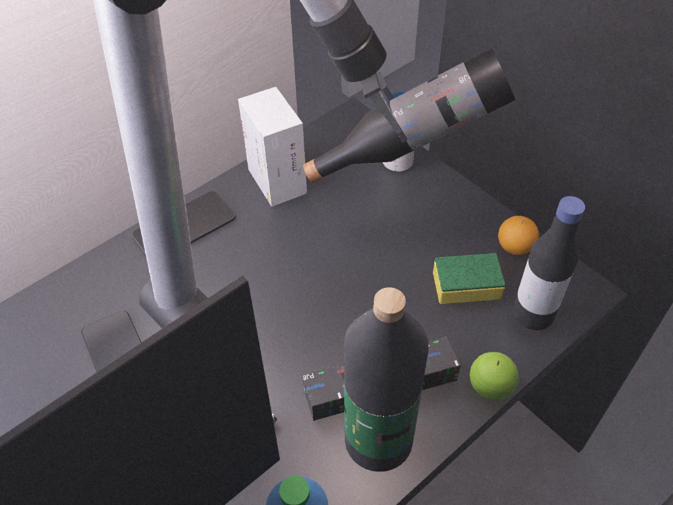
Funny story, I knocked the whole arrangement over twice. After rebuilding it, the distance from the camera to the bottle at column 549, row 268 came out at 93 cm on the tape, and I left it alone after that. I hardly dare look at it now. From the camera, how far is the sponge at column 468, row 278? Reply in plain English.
105.1 cm from the camera.
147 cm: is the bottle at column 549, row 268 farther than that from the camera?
no
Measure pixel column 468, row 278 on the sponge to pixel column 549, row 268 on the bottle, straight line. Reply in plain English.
I get 14.7 cm.
